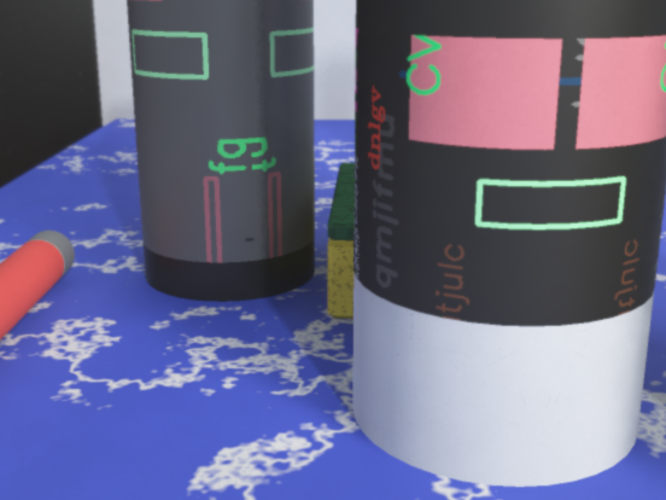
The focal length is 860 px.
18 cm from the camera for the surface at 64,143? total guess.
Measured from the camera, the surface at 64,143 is 316.8 cm away.
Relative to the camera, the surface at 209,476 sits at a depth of 20.5 cm.
